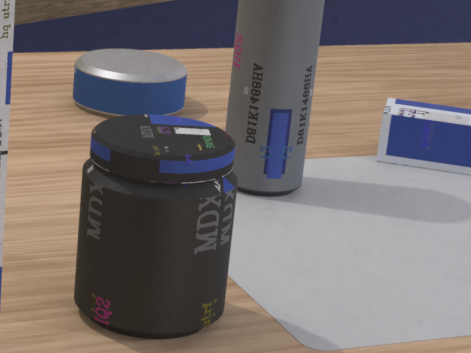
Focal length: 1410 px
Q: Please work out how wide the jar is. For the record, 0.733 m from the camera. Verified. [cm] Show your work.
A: Depth ≈ 73.3 cm (as stated)
Opposite edges: (79, 219), (232, 234)
Size in pixels = √((232 - 79)² + (234 - 219)²) = 154 px
True size = depth · size in pixels / focal length = 73.3 · 154 / 1410 = 8.0 cm
